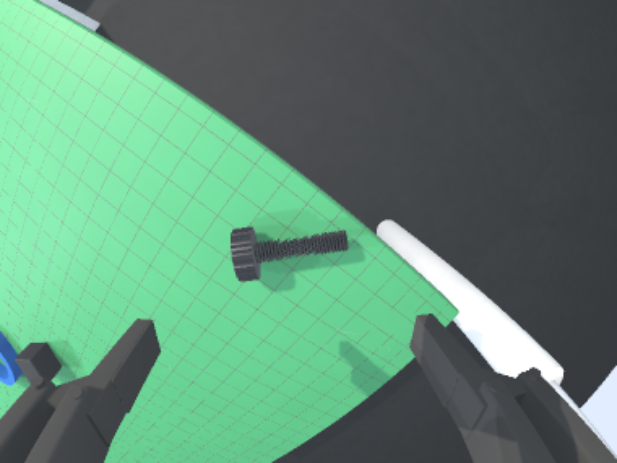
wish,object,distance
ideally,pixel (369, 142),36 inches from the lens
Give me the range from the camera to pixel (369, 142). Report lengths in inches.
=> 40.2
